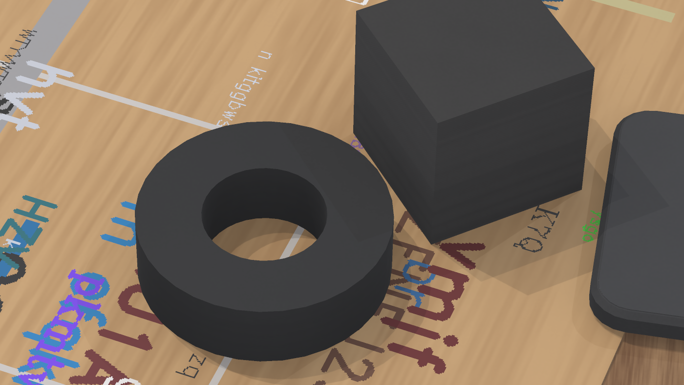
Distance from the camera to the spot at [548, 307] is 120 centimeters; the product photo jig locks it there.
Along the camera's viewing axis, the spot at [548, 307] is 120 centimeters out.
